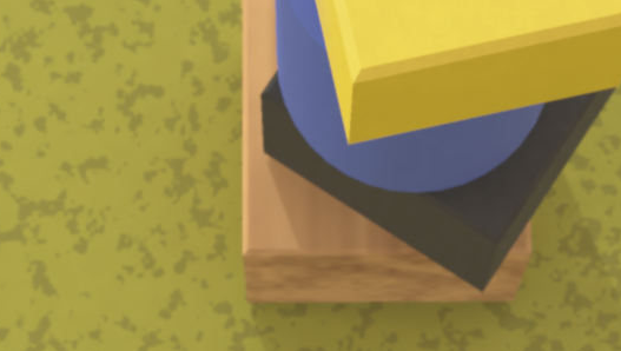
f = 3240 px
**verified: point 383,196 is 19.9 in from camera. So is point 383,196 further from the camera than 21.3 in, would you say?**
no

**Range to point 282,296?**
22.4 in

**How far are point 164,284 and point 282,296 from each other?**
0.9 in

